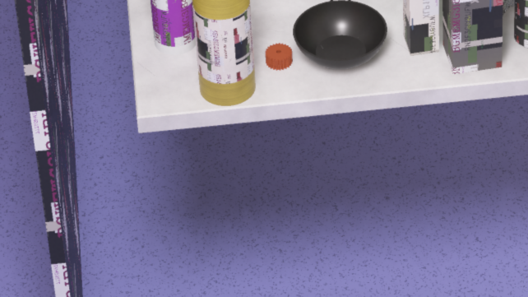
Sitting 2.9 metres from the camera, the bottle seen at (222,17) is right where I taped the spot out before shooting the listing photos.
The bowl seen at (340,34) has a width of 0.11 metres.
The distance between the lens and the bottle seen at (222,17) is 2.9 metres.
